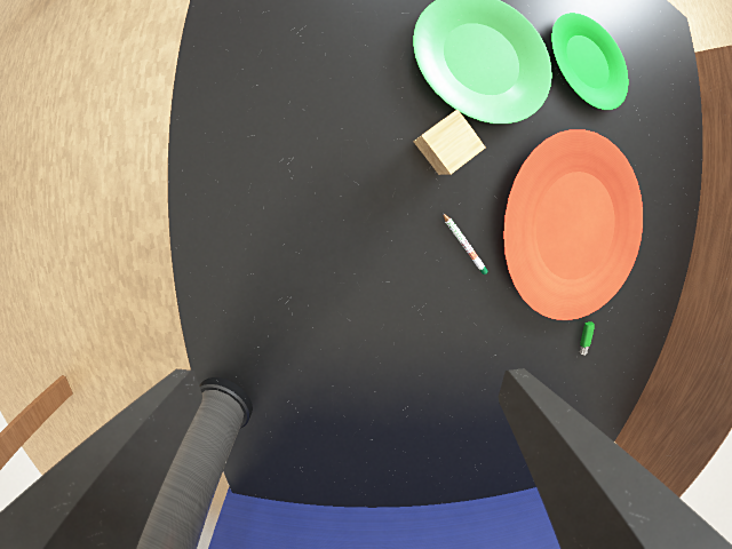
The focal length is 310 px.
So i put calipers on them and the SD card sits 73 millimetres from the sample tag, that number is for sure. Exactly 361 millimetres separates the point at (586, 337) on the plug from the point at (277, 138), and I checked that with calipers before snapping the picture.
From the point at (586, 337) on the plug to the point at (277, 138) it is 361 millimetres.
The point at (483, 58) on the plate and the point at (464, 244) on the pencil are 160 millimetres apart.
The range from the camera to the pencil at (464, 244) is 242 millimetres.
